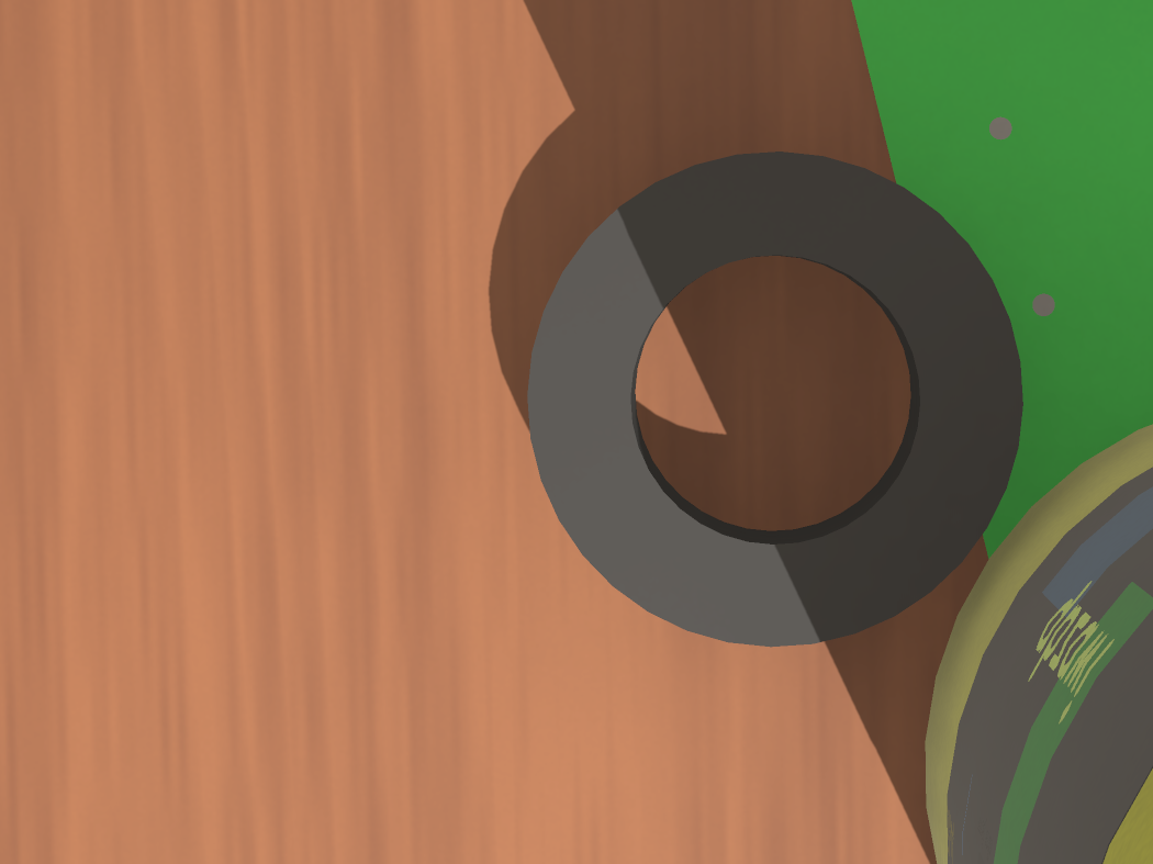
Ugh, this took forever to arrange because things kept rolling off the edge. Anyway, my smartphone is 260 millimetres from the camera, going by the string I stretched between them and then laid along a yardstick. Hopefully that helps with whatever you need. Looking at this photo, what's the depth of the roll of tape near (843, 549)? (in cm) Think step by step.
Physical size ~ 5.4 cm
Edge pixels: (570, 535), (979, 262)
Apparent size = sqrt((979 - 570)**2 + (535 - 262)**2) = 492 px
Focal length ~ 3350 px
Depth = focal length * physical size / apparent size = 3350 * 5.4 / 492 = 36.8 cm
